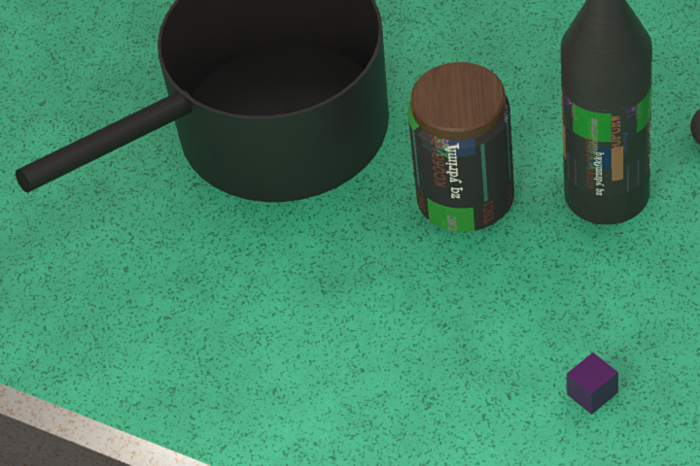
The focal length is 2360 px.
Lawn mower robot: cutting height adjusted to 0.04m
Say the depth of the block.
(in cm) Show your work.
Real span: about 4.2 cm
Endpoints: (574, 400), (610, 365)
Span in the image = sqrt((610 - 574)^2 + (400 - 365)^2) = 50 px
Distance from the camera = focal length * real span / span in the image = 2360 * 4.2 / 50 = 198.2 cm
